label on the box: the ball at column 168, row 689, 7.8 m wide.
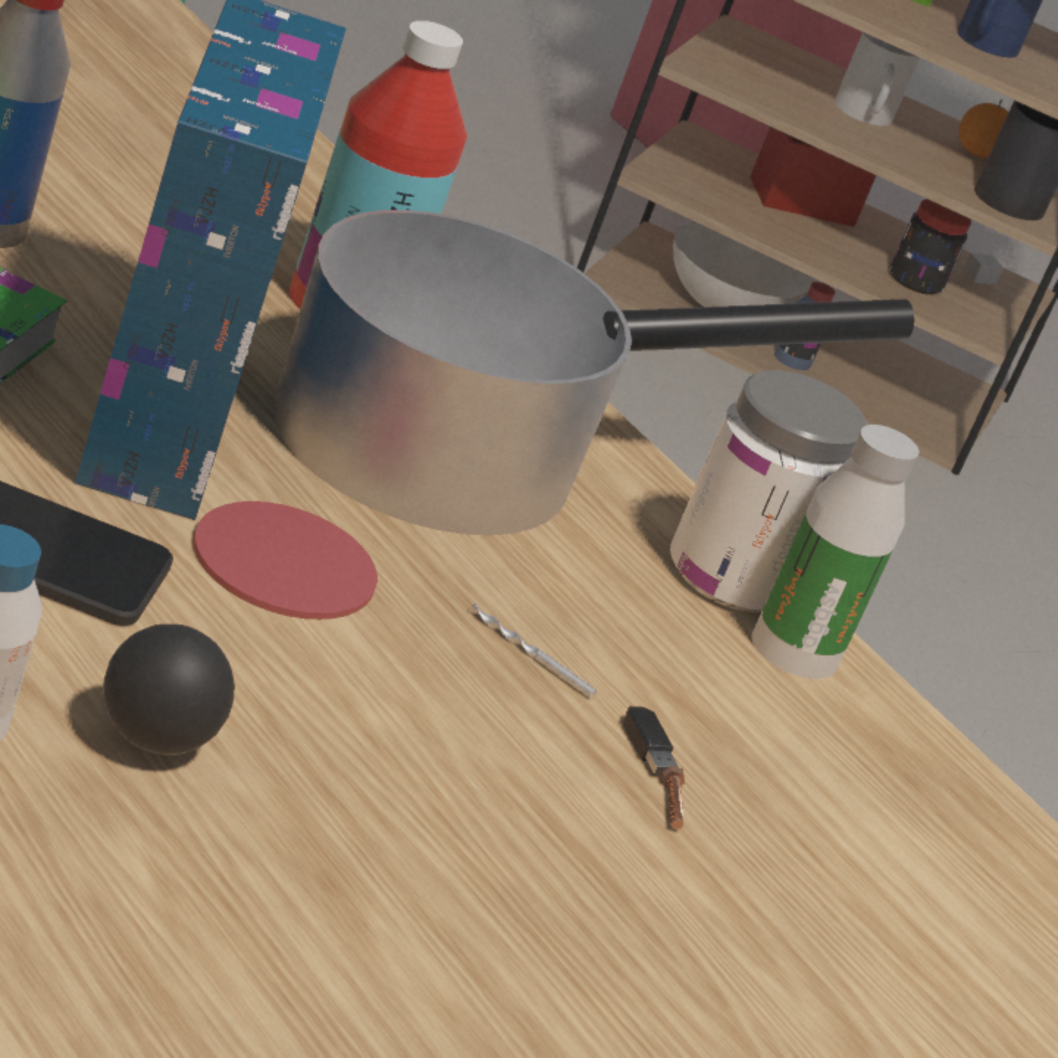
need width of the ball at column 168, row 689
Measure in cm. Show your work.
7.8 m can't be right, so I'll go by the picture.
Depth ≈ 123.5 cm
Endpoints: (103, 689), (234, 689)
Apparent span = 234 - 103 = 131 px
Focal length ≈ 2900 px
Actual span = depth * apparent span / focal length = 123.5 * 131 / 2900 = 5.6 cm
